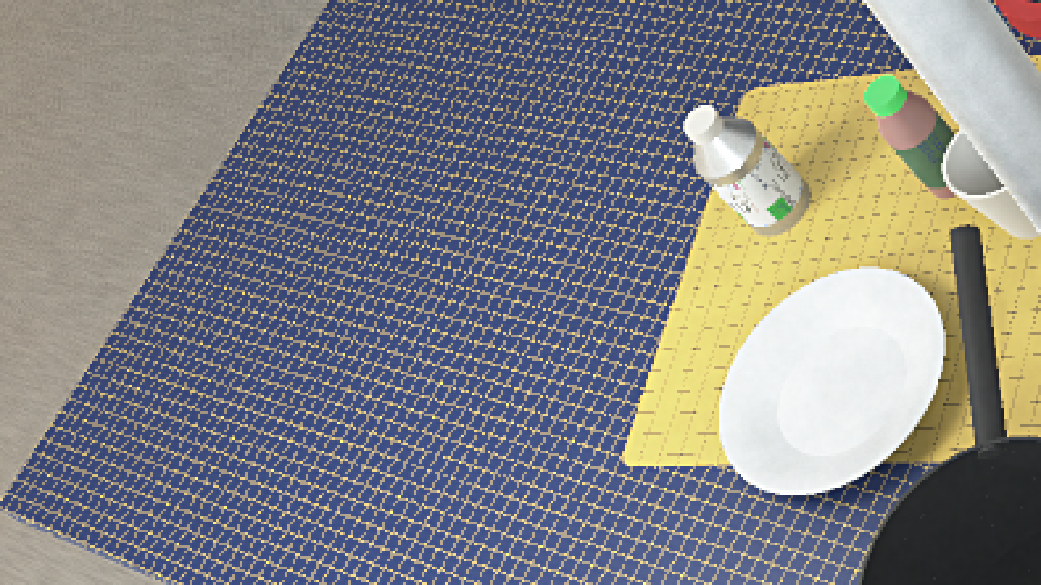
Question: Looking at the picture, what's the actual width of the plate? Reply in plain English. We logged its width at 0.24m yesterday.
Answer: It's 0.24m.

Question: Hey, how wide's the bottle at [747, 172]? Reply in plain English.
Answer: 0.07m wide.

